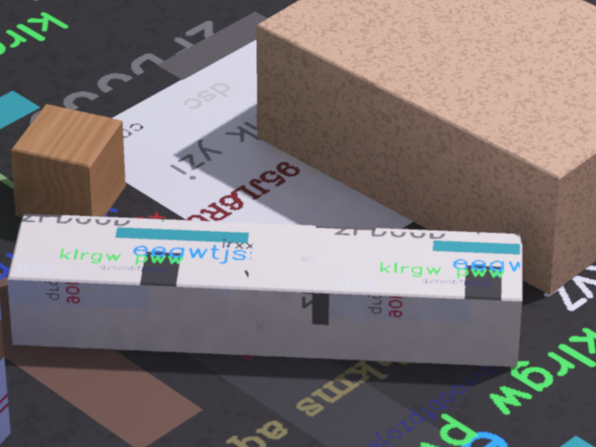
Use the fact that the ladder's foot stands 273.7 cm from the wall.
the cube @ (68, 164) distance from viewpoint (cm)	116.2
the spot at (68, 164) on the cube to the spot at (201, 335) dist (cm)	10.6
